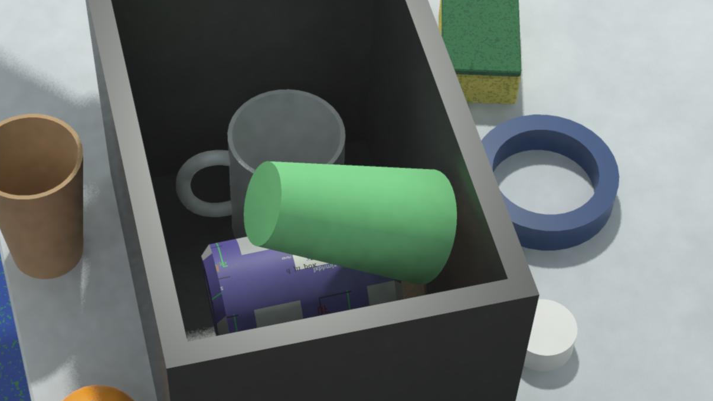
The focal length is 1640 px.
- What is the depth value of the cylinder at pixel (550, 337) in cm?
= 108.8
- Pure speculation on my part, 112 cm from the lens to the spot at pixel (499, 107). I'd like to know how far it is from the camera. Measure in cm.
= 123.1
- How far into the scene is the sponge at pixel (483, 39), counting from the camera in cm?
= 121.9
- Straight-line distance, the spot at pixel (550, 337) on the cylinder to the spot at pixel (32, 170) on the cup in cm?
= 36.7
